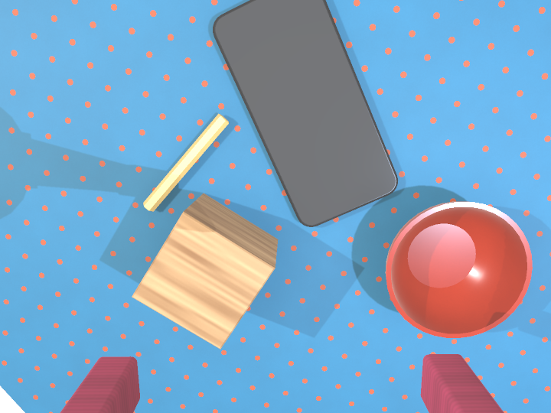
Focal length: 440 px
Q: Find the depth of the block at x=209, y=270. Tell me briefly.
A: 9.8 inches, roughly.
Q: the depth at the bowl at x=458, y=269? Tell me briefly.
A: It's about 11.9 inches away.
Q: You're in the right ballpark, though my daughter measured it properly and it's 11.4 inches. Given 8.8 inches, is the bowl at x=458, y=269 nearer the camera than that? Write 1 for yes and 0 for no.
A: 0
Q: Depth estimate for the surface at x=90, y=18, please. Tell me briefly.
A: The camera is 10.6 inches from the surface at x=90, y=18.
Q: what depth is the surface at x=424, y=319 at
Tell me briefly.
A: It's 10.8 inches away.
